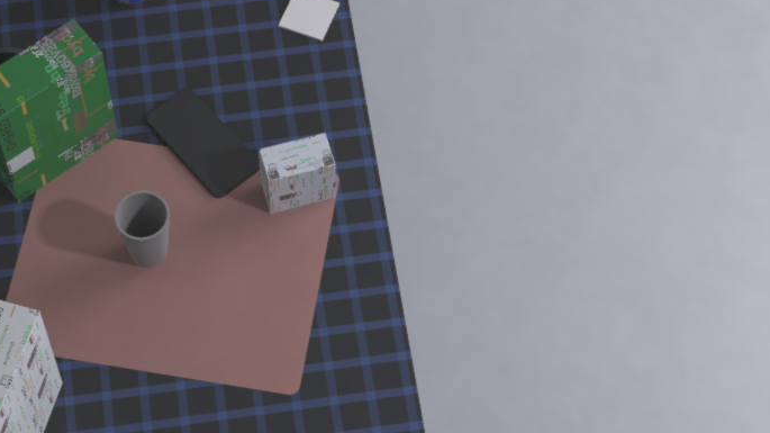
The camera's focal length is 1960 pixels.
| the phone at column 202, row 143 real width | 7 cm |
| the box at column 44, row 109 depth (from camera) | 233 cm |
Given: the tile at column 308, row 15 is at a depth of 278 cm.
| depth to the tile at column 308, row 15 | 278 cm |
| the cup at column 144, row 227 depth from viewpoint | 259 cm |
